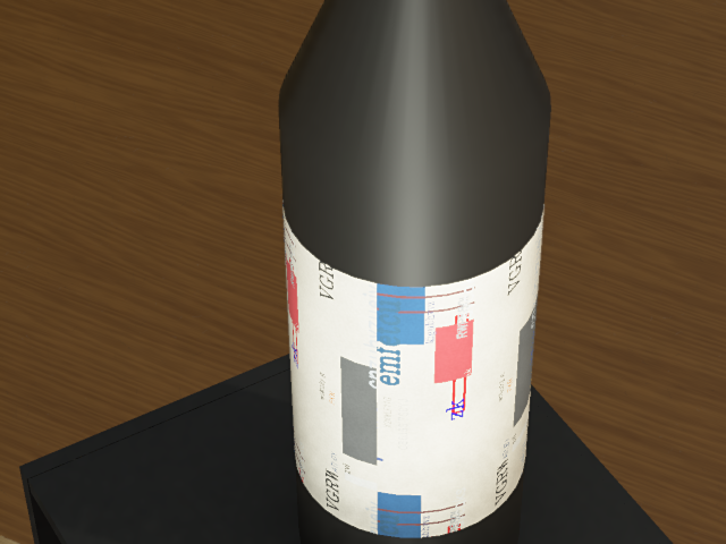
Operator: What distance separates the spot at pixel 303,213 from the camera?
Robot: approx. 0.542 metres
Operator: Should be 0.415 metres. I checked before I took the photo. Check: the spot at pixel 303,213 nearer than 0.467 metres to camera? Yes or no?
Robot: yes
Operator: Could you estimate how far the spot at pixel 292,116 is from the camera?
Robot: approx. 0.405 metres
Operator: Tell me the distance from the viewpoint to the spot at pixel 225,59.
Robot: approx. 2.066 metres
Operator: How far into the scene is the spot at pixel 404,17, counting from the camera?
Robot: approx. 0.382 metres
